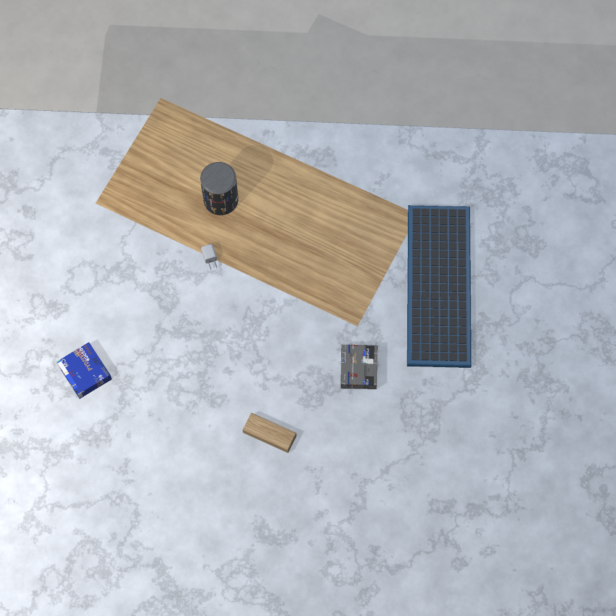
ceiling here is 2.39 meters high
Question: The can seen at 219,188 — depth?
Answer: approximately 3.42 meters

